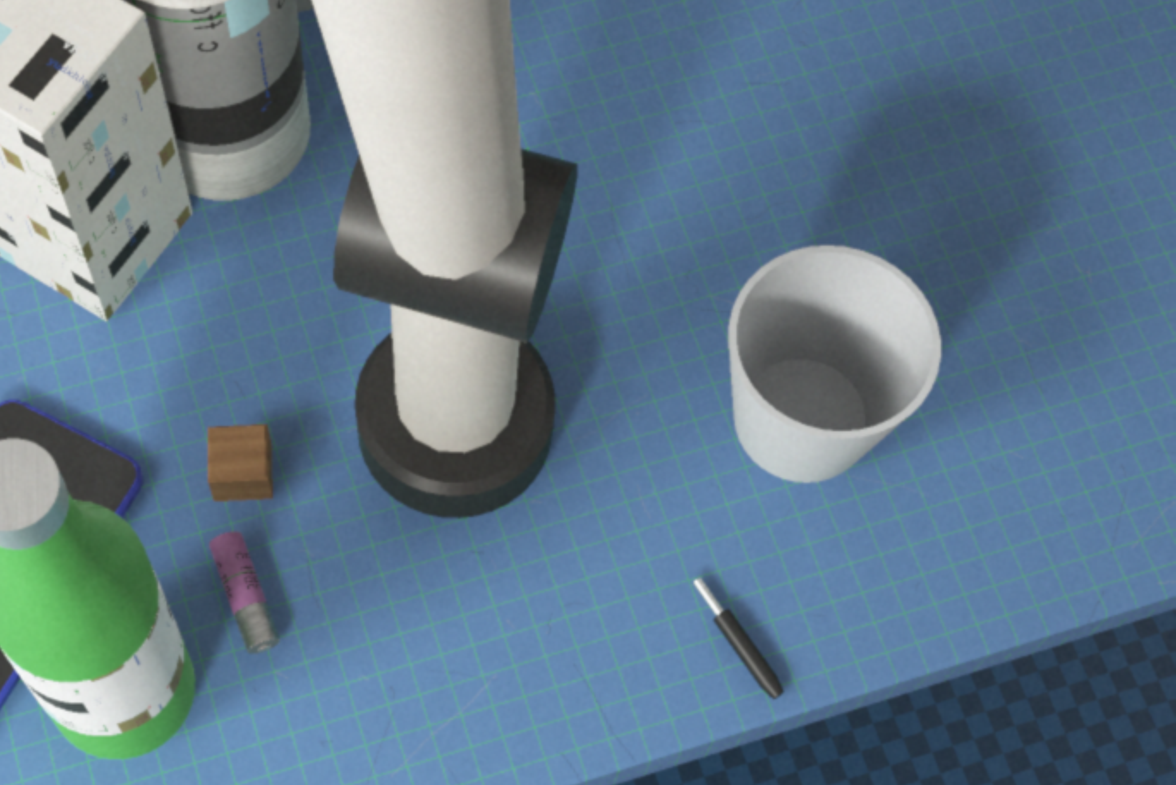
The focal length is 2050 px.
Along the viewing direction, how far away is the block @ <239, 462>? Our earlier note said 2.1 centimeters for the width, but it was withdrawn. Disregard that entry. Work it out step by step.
Physical span ≈ 2.6 cm
Endpoints: (208, 462), (272, 462)
Span in pixels = 272 − 208 = 64 px
Depth = focal length × physical span ÷ span in pixels = 2050 × 2.6 ÷ 64 = 83.3 cm
